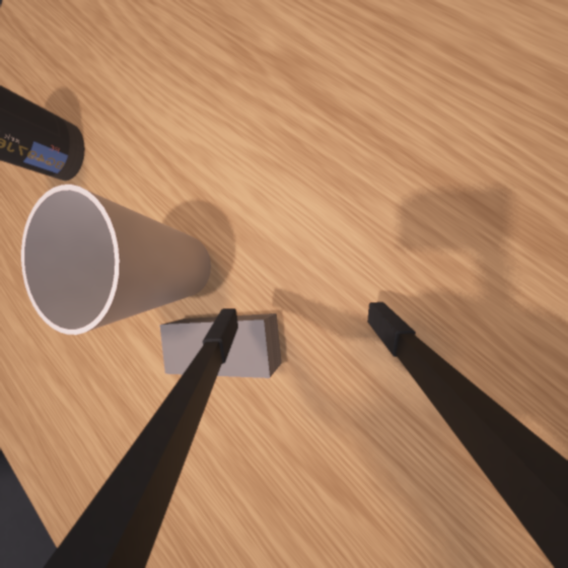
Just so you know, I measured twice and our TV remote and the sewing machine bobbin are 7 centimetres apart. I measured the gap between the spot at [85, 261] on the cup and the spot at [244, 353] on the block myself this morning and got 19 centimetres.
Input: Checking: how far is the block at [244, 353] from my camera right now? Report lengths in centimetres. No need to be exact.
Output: Approximately 23 centimetres.
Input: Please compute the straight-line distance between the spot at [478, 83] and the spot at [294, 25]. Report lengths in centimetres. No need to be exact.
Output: Approximately 19 centimetres.
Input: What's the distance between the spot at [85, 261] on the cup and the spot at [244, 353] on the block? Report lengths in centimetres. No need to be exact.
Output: 19 centimetres.
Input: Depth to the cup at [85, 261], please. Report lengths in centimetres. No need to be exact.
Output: Approximately 23 centimetres.
